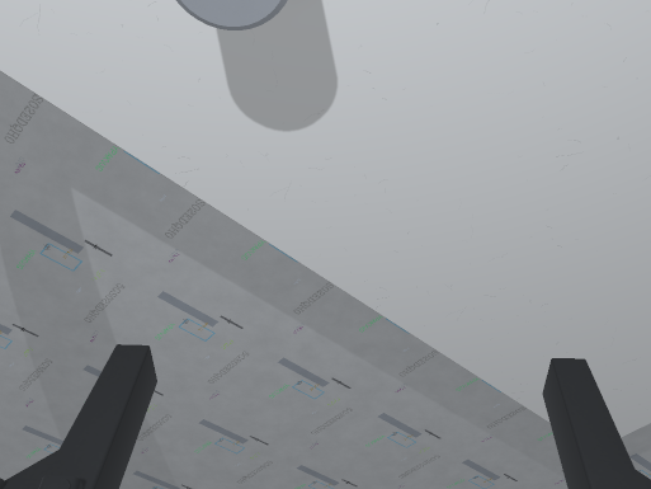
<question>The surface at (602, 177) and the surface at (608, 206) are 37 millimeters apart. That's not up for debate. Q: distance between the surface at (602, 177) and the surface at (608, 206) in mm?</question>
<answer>37 millimeters</answer>
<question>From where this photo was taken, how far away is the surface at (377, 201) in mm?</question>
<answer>633 millimeters</answer>
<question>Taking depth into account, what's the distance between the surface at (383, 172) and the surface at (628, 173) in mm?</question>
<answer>225 millimeters</answer>
